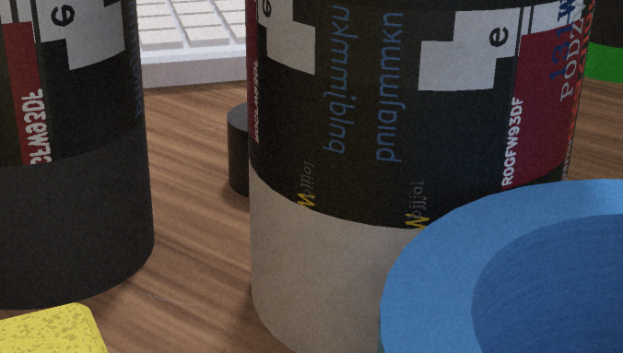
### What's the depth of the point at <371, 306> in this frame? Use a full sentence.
The point at <371, 306> sits 19 centimetres from the camera.

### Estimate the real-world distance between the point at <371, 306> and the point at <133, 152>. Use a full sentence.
The direct distance between the point at <371, 306> and the point at <133, 152> works out to 7.6 centimetres.

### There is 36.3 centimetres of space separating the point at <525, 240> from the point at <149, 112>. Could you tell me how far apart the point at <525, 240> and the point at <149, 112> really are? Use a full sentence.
The 3D distance between the point at <525, 240> and the point at <149, 112> comes to 36.3 centimetres.

